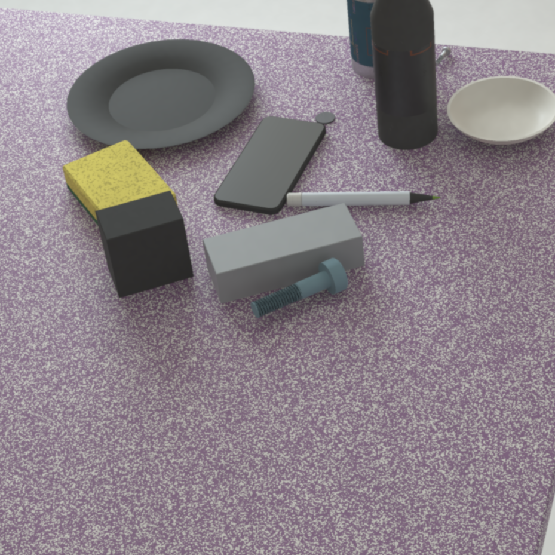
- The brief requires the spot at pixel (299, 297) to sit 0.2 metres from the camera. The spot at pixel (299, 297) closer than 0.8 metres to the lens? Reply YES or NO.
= NO
